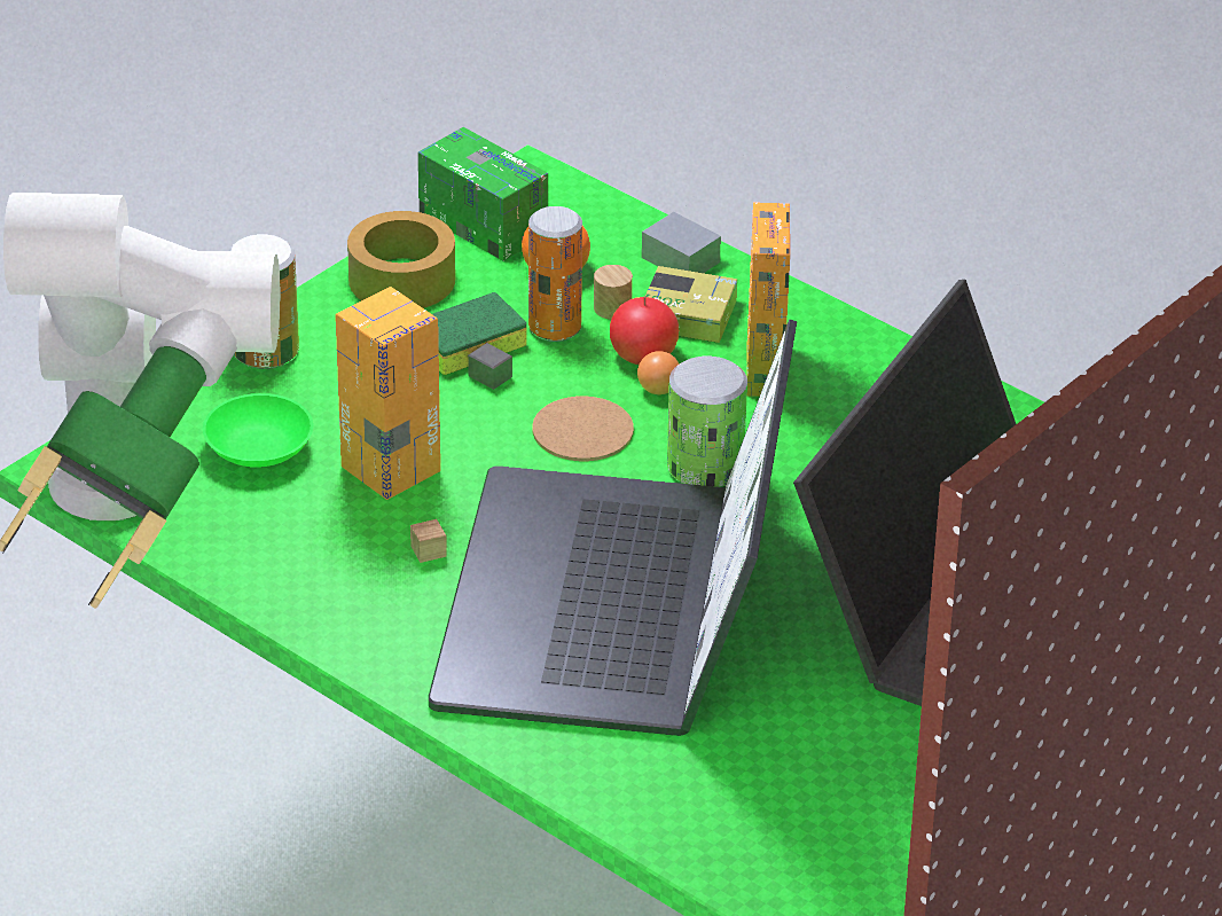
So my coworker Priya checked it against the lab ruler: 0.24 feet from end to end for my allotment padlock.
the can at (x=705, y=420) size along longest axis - 0.4 feet
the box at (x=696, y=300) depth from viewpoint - 12.7 feet
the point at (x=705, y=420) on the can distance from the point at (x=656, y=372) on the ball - 0.5 feet
